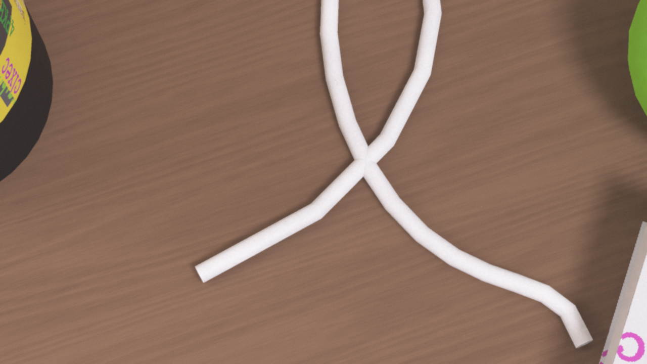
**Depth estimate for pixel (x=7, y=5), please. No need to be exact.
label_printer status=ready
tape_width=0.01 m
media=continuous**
approximately 0.44 m

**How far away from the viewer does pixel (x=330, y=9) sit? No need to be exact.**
approximately 0.51 m

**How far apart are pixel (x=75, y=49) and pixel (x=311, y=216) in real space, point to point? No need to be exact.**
approximately 0.11 m

